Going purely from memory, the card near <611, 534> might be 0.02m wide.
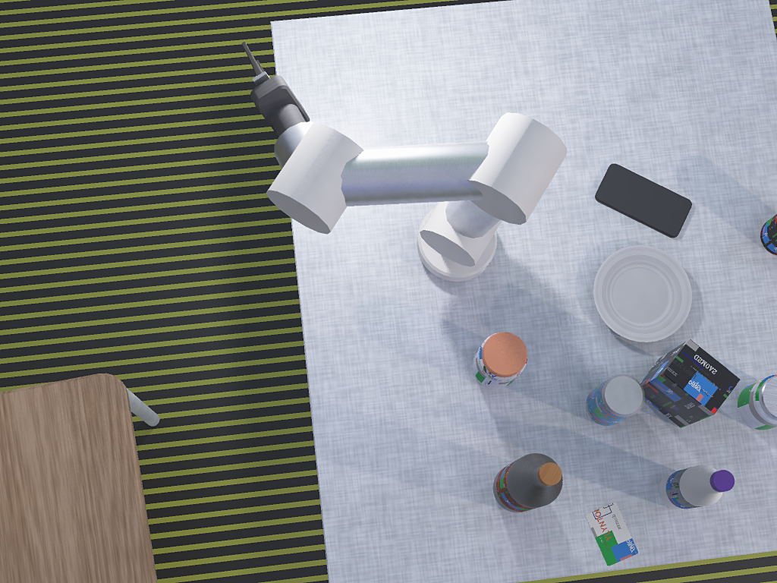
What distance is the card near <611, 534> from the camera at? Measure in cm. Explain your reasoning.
Physical span ≈ 5.2 cm
Opposite edges: (597, 540), (626, 527)
Span in the image = √((626 − 597)² + (540 − 527)²) = 32 px
Focal length ≈ 1190 px
Distance = focal length × physical span ÷ span in the image = 1190 × 5.2 ÷ 32 = 193.4 cm
